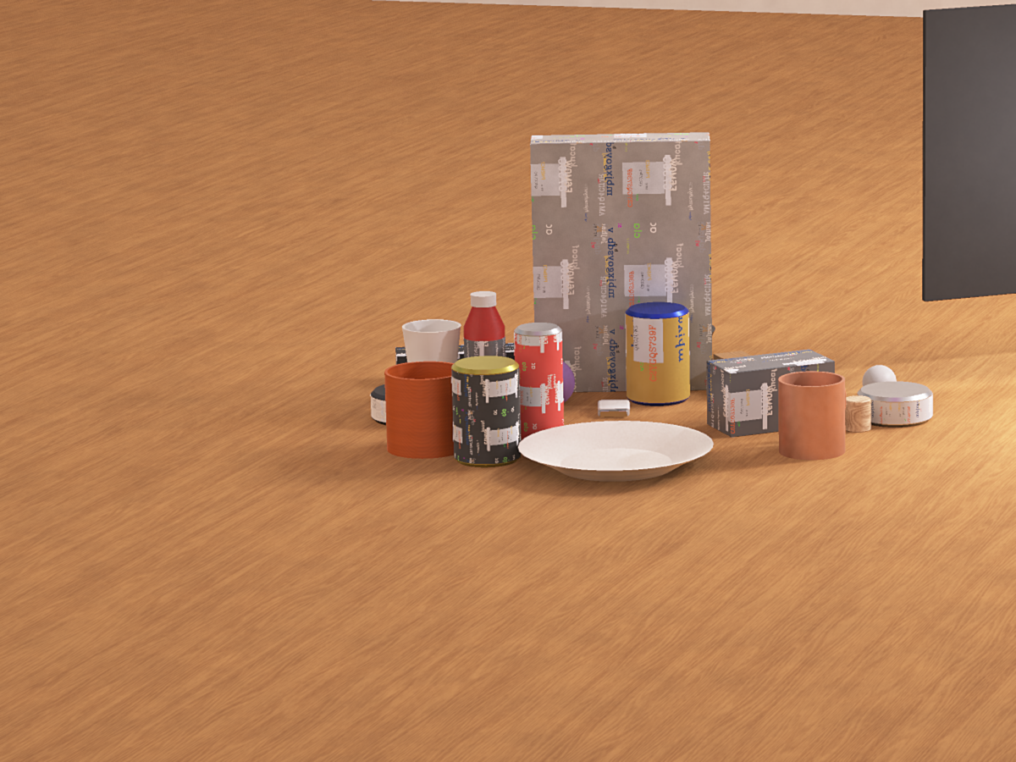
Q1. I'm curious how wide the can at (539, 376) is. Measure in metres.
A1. 0.05

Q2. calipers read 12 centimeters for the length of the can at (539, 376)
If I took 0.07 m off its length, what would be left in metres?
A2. 0.05

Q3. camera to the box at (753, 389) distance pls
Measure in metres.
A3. 3.94

